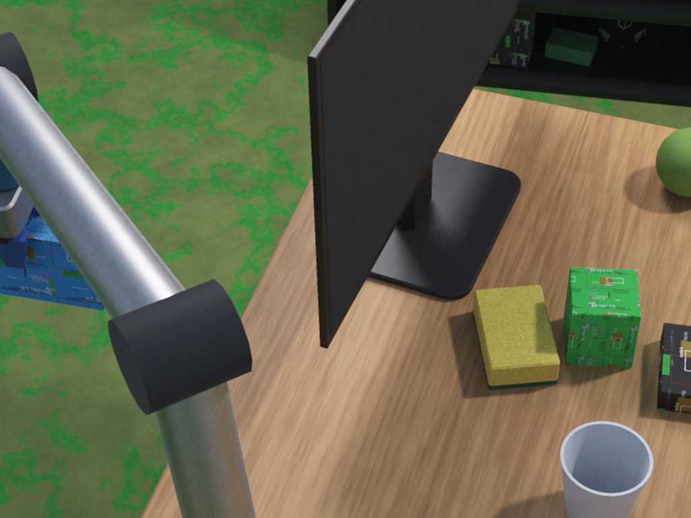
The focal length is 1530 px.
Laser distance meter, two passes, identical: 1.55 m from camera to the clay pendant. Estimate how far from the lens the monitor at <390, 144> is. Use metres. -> 1.53
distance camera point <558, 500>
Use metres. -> 1.51
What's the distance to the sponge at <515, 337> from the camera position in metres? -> 1.61
